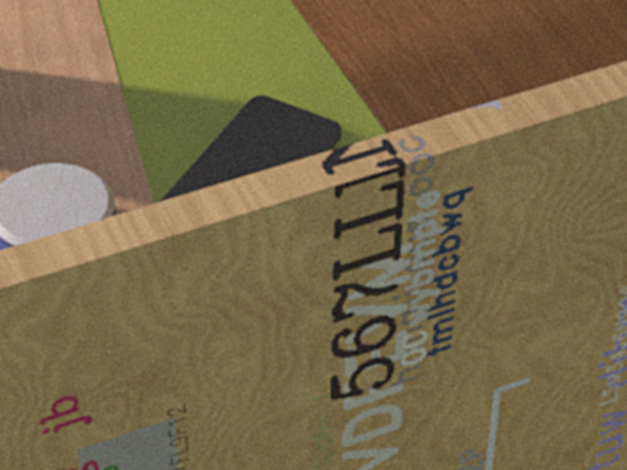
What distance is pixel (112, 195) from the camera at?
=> 1329 mm.
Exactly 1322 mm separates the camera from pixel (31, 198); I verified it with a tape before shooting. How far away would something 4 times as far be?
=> 5288 mm.
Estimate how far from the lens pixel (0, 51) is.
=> 1488 mm.
